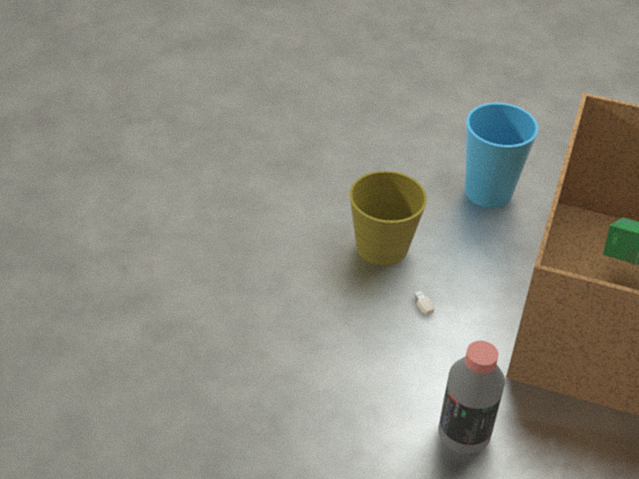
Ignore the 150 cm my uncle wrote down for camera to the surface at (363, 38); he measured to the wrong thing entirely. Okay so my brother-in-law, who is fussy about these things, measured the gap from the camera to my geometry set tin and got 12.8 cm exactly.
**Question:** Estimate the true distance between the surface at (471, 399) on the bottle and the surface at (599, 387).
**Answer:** 17.4 cm

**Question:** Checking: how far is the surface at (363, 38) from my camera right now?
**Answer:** 161.9 cm

